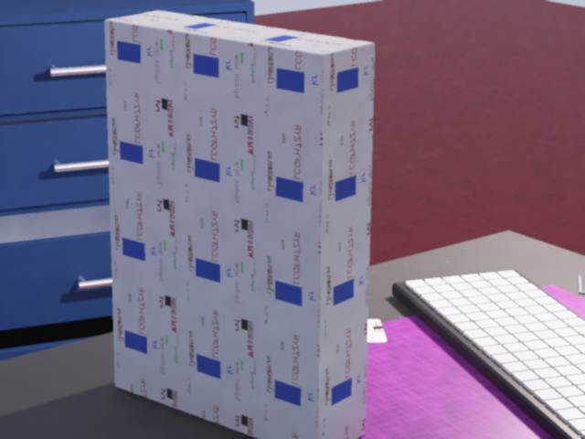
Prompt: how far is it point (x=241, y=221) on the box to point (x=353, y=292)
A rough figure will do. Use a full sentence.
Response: Measured in 3D, the distance from point (x=241, y=221) on the box to point (x=353, y=292) is 10 centimeters.

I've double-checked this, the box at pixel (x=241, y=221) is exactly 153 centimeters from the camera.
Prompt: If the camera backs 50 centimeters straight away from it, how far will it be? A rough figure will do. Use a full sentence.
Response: It works out to 203 centimeters.

